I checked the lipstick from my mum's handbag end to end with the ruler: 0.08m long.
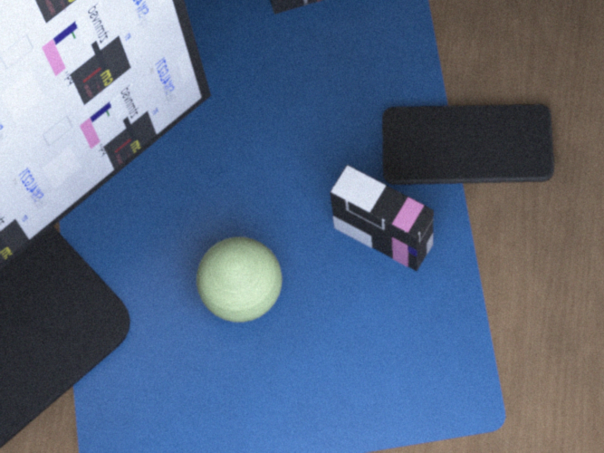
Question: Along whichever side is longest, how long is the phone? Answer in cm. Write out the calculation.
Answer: Distance: about 133.9 cm
Opposite edges: (382, 146), (552, 142)
Apparent size = sqrt((552 - 382)^2 + (146 - 142)^2) = 170 px
Focal length: about 1610 px
Physical size = distance * apparent size / focal length = 133.9 * 170 / 1610 = 14.1 cm
